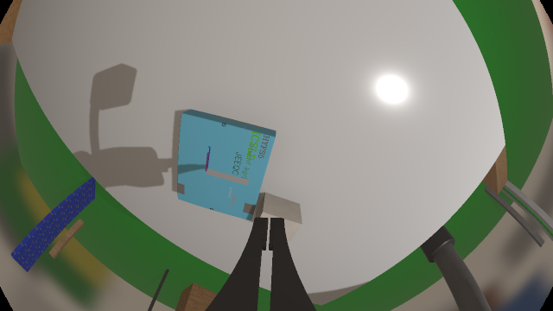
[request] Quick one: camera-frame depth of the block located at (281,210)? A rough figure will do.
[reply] 23 centimeters
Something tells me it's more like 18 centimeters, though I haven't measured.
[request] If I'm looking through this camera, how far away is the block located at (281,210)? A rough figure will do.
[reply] 23 centimeters
